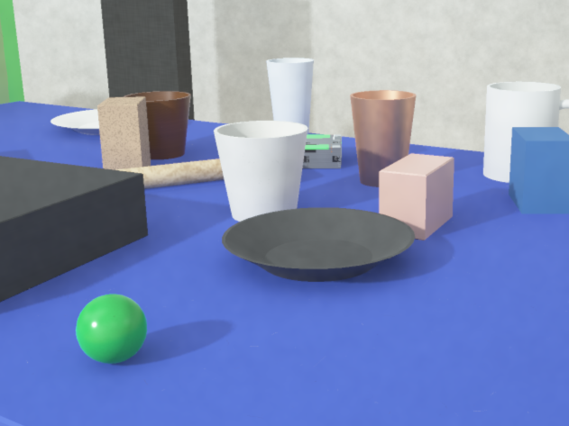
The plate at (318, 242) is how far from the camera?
Approximately 70.2 centimetres.
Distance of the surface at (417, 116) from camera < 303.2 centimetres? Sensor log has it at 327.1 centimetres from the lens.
No.
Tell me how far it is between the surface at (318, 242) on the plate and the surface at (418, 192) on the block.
Approximately 9.9 centimetres.
